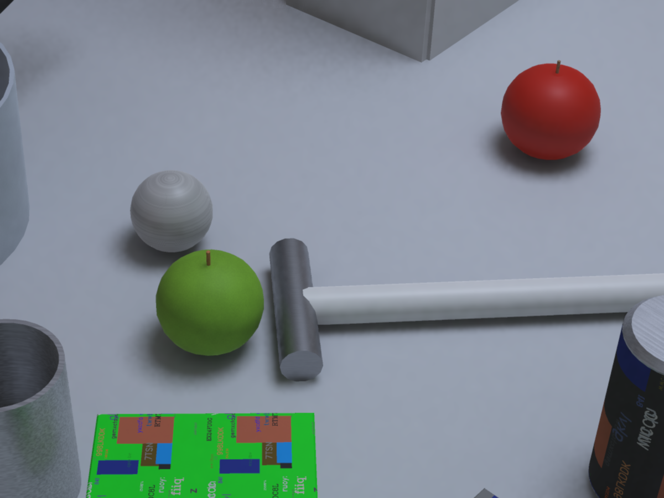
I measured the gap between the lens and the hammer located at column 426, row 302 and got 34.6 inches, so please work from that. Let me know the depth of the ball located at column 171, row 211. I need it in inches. 35.6 inches.
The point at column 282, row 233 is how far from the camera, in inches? 38.1 inches.
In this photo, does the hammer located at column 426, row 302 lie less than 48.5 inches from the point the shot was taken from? yes
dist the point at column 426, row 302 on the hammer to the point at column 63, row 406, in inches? It comes to 10.7 inches.
